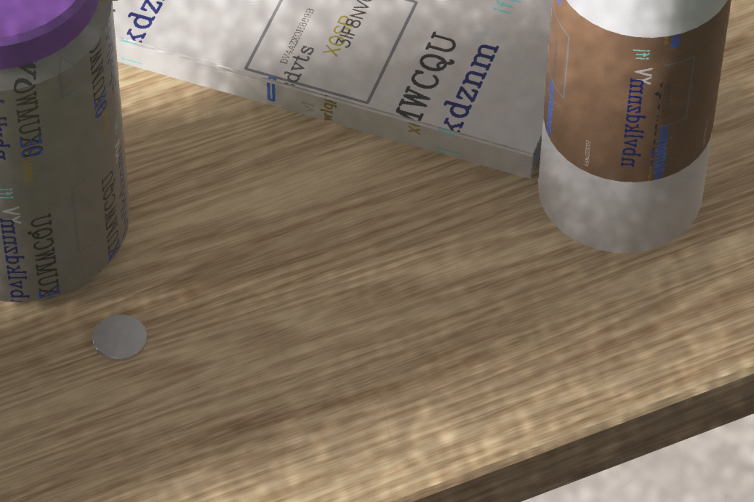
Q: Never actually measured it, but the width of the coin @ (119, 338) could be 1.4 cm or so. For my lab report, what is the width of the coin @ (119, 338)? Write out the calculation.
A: Depth: about 111.3 cm
Opposite edges: (92, 337), (146, 337)
Size in pixels = 146 - 92 = 54 px
Focal length: about 3170 px
Real size = depth * size in pixels / focal length = 111.3 * 54 / 3170 = 1.9 cm
